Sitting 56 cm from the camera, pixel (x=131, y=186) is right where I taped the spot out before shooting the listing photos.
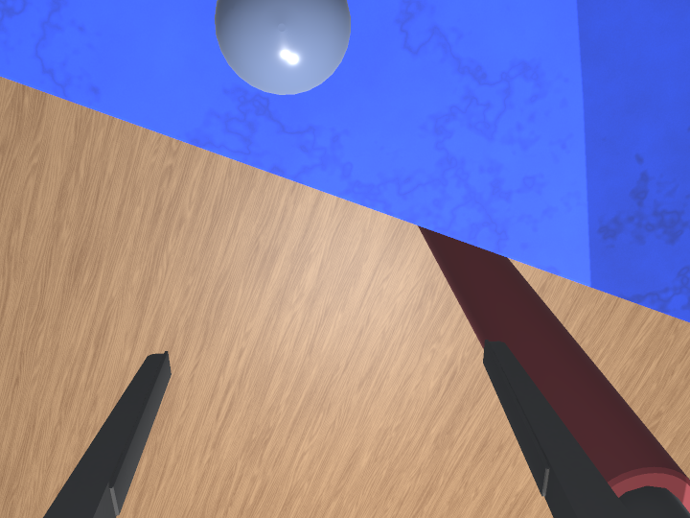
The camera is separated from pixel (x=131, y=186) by 56 cm.
